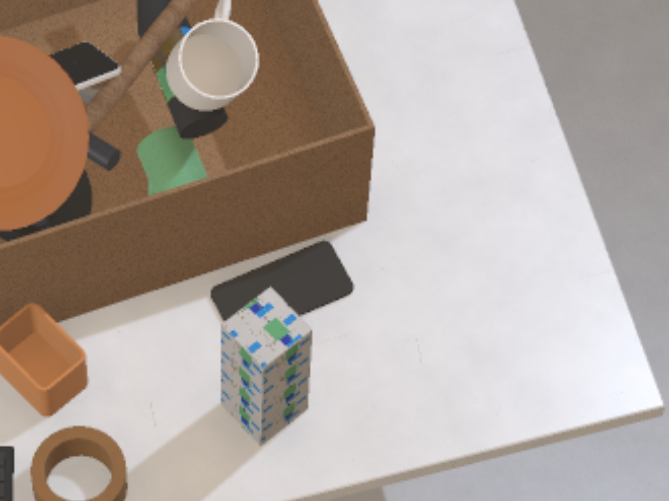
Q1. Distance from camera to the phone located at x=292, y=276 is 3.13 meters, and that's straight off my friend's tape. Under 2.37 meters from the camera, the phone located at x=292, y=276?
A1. no

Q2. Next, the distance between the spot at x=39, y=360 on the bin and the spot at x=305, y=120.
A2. ~0.39 meters

